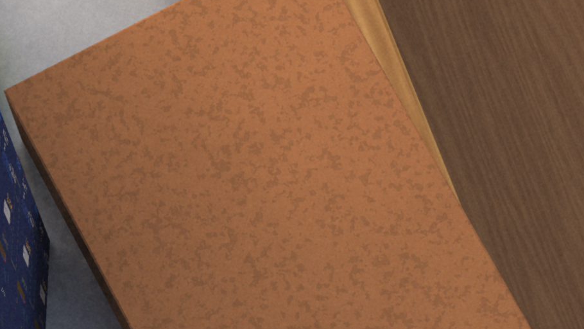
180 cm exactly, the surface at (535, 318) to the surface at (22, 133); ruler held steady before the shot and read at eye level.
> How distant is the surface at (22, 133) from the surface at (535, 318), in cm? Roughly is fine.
180 cm.
